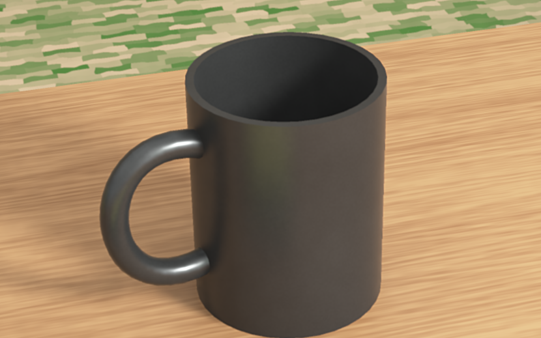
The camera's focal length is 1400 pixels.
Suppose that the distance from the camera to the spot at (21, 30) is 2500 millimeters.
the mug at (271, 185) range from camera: 456 millimeters
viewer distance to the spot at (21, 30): 2500 millimeters
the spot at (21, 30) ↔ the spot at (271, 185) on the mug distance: 2107 millimeters
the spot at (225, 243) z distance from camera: 476 millimeters
